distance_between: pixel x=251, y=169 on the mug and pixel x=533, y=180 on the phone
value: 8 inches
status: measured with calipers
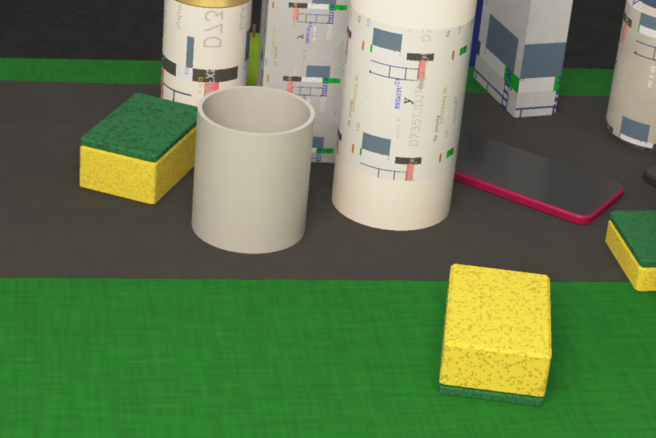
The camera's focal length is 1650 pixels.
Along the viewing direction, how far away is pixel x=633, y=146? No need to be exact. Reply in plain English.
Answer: It's 42 inches away.
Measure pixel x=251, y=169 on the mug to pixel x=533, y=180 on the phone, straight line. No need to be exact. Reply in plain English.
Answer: 8 inches
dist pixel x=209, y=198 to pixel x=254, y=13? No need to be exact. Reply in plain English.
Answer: Straight line: 75 inches.
